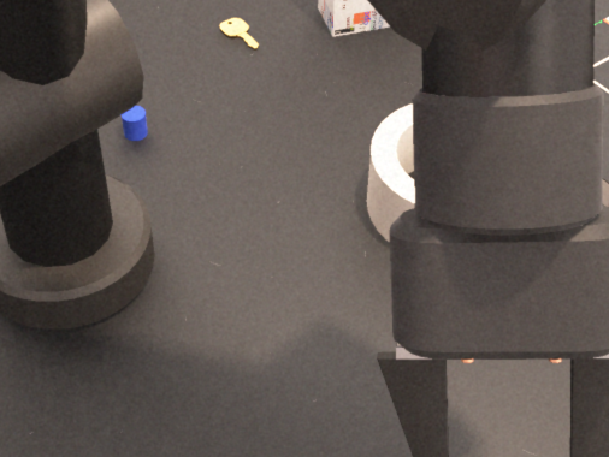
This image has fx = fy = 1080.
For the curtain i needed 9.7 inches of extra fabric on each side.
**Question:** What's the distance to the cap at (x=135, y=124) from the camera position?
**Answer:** Maybe 30.2 inches.

